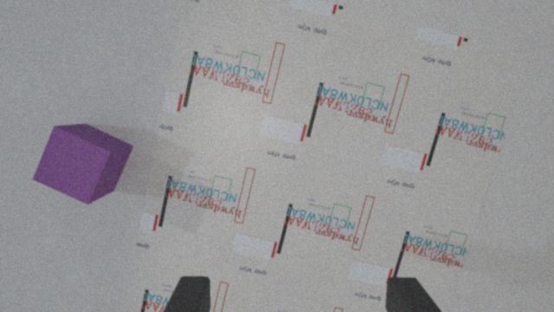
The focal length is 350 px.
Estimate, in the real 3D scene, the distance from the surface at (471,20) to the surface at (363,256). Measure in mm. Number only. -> 159
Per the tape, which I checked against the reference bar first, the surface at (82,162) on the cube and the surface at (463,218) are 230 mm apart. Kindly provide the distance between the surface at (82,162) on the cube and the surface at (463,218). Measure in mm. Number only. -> 230
